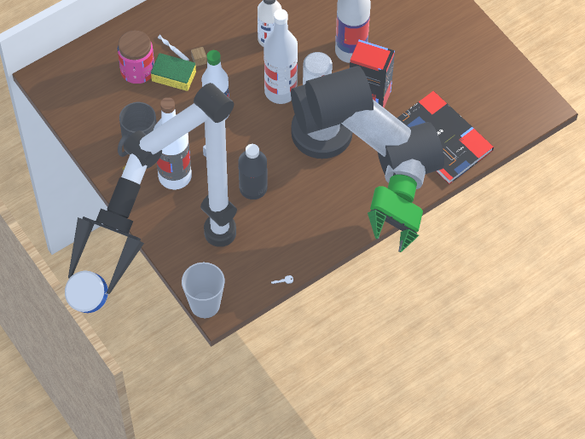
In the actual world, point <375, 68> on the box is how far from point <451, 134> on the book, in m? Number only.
0.25
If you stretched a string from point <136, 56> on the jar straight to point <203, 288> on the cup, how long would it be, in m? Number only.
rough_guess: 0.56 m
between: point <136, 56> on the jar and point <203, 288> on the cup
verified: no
0.58
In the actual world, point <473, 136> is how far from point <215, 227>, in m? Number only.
0.65
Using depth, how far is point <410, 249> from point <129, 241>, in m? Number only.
1.5
